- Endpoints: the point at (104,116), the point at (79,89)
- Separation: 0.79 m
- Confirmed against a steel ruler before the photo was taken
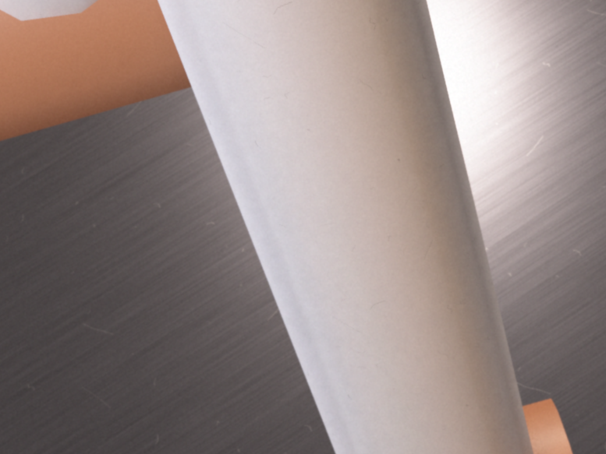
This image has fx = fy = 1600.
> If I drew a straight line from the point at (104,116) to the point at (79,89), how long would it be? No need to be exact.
0.79 m, going by the figure you gave.
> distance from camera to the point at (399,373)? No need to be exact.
It's 0.73 m away.
